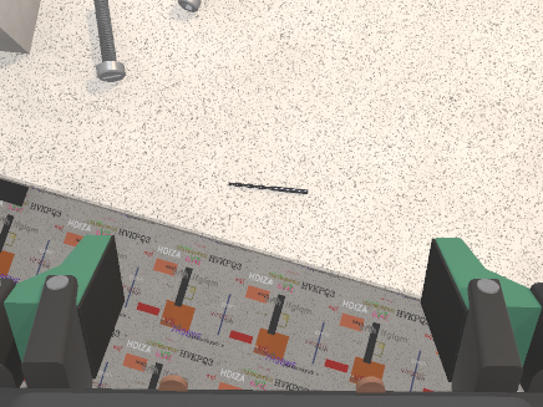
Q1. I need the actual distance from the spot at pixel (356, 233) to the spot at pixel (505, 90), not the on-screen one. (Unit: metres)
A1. 0.143 m

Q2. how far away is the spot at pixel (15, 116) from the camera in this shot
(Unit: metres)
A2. 0.381 m

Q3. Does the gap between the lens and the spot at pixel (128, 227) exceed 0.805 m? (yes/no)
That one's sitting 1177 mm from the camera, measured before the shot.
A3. Yes

